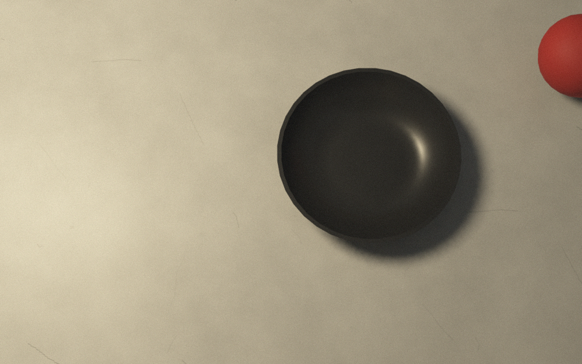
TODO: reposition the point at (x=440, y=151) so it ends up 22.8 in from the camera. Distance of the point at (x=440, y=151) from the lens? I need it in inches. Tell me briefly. It's 26.9 in away.
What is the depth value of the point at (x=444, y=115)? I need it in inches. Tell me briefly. 26.8 in.
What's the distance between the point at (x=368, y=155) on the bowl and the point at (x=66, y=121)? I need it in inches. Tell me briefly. Around 8.8 in.
